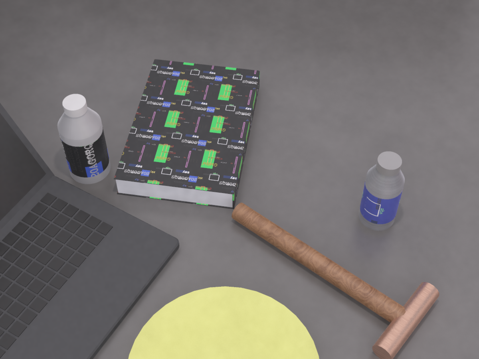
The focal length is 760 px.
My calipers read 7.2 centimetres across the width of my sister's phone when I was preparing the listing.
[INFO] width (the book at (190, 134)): 16.9 centimetres.
